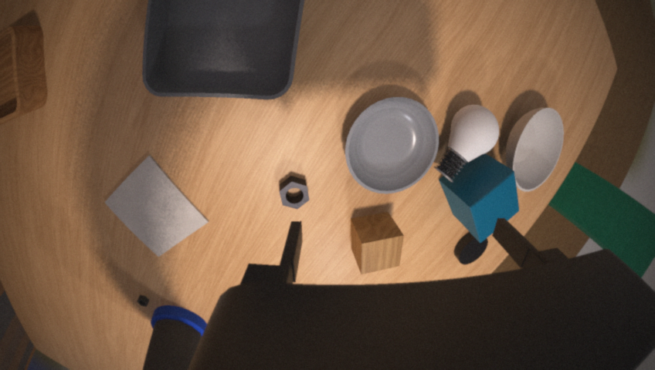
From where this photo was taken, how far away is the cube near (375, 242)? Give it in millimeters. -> 243 millimetres
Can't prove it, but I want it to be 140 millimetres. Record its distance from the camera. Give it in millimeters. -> 243 millimetres
